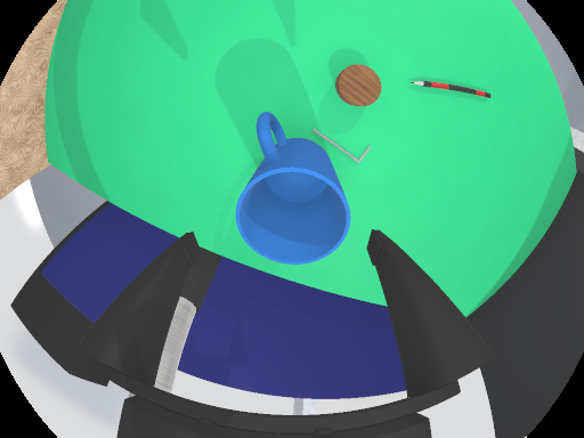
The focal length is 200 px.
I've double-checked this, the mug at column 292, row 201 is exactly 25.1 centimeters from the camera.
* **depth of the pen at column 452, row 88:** 14.7 centimeters
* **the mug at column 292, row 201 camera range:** 25.1 centimeters
